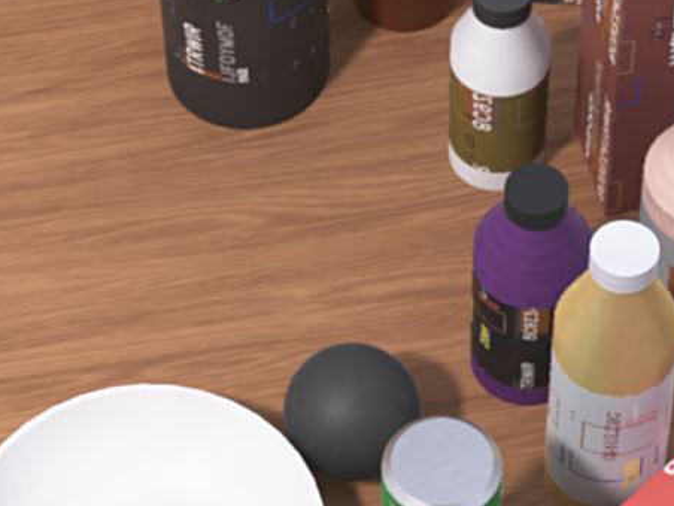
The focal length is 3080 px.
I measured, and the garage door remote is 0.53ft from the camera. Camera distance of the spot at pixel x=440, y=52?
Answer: 5.4ft, roughly.
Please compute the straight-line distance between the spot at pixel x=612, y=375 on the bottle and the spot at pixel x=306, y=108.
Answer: About 1ft apart.
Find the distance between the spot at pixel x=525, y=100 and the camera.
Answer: 5.1ft or so.
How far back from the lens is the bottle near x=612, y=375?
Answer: Around 4.5ft.
